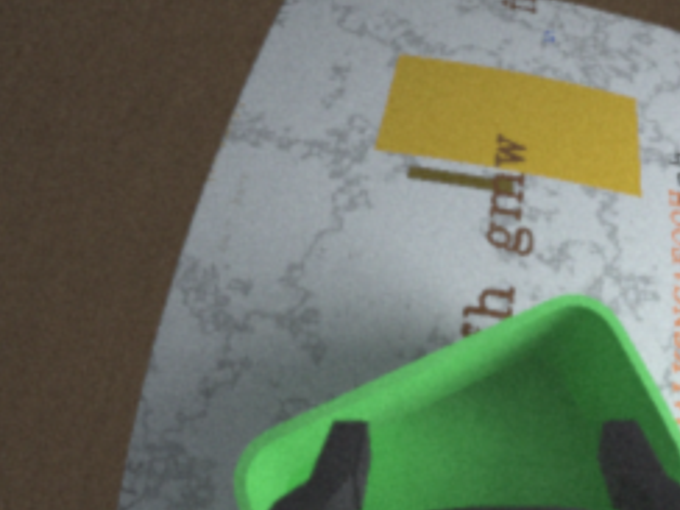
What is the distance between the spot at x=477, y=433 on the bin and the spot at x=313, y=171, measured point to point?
approximately 18.3 cm

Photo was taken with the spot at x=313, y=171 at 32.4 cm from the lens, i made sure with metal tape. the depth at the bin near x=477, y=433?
approximately 24.8 cm

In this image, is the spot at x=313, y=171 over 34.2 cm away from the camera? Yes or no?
no

